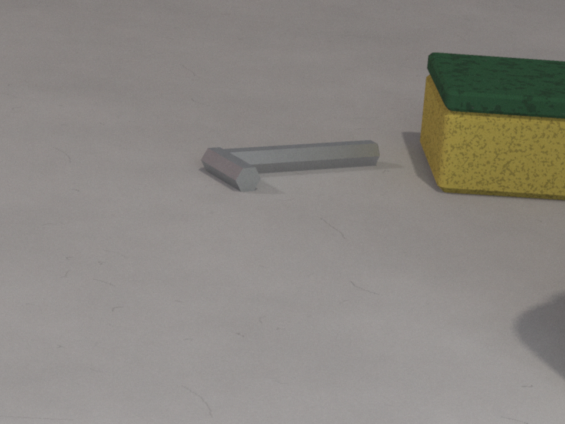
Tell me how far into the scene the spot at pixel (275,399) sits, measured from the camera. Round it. 16 inches.
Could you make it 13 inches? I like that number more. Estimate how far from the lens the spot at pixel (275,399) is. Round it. 16 inches.
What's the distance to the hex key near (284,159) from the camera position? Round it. 23 inches.
